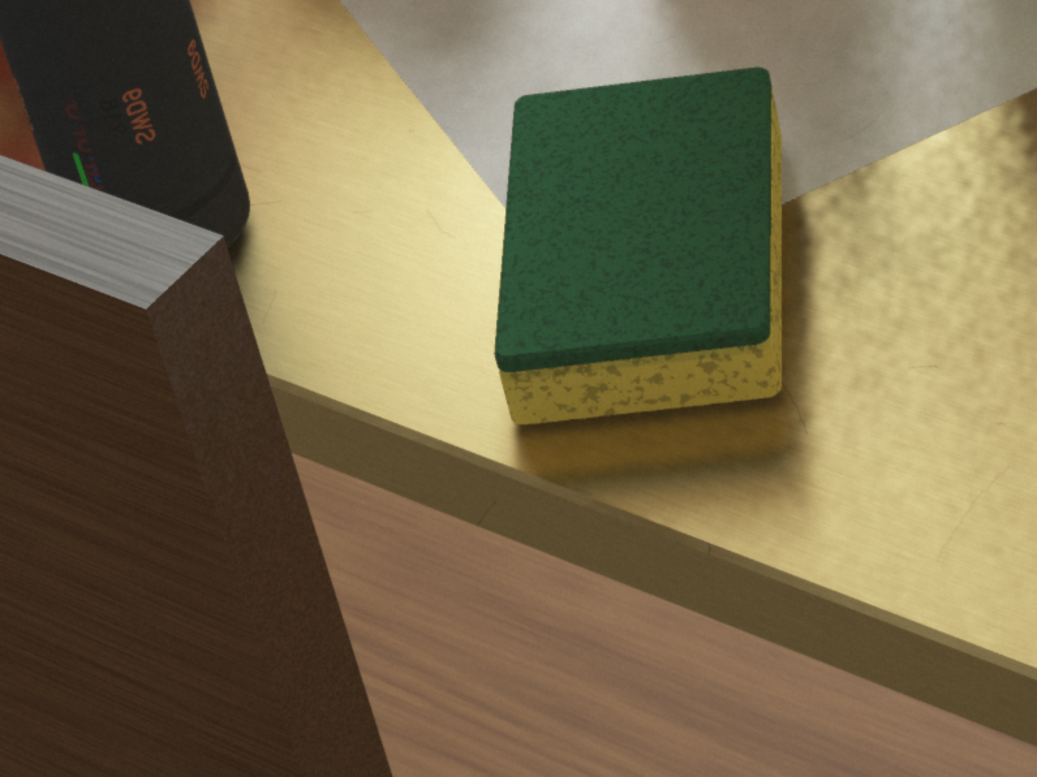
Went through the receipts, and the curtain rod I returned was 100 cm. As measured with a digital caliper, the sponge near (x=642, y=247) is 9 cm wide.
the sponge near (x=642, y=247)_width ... 9 cm
